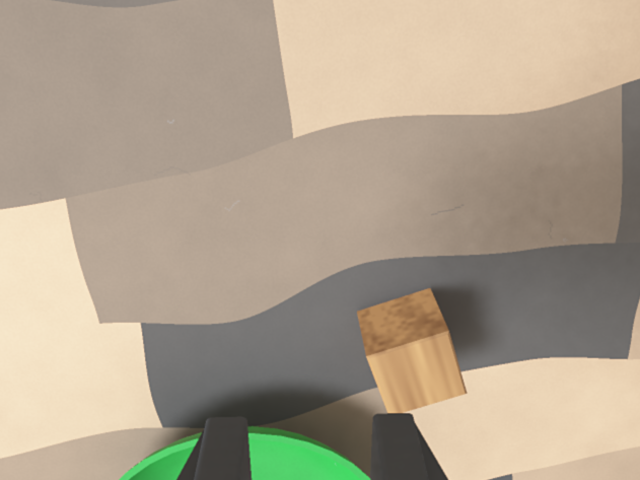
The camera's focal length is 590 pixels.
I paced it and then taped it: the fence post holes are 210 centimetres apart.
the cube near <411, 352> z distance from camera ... 20 centimetres
